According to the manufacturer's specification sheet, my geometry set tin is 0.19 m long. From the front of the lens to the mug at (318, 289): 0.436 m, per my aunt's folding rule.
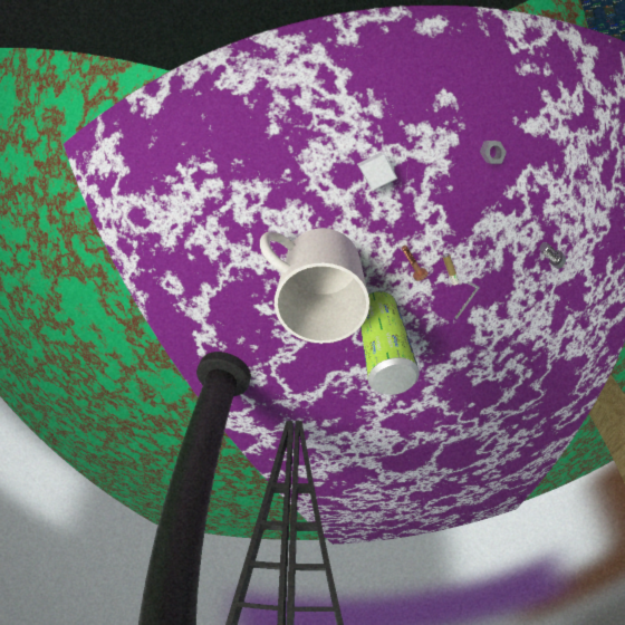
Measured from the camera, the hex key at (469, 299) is 0.435 m away.
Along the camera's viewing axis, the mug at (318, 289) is 0.436 m out.
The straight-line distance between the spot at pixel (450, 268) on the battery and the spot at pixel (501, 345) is 0.222 m.
